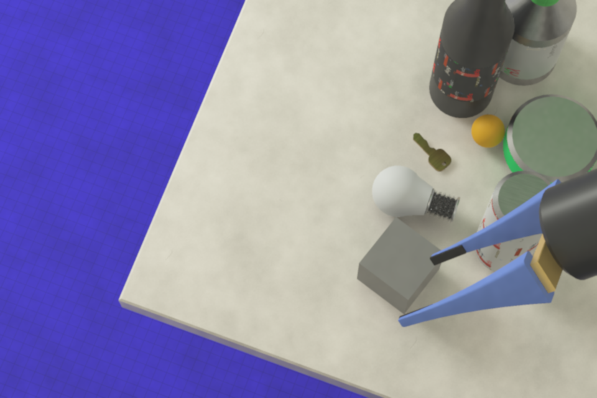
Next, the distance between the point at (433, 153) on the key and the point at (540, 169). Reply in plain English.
I get 100 millimeters.
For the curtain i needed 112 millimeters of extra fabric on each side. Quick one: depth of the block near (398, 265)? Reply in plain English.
1177 millimeters from the camera.
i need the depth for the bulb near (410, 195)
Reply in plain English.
The depth is 1209 millimeters.
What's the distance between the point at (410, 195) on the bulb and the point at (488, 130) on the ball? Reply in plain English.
Just about 99 millimeters.
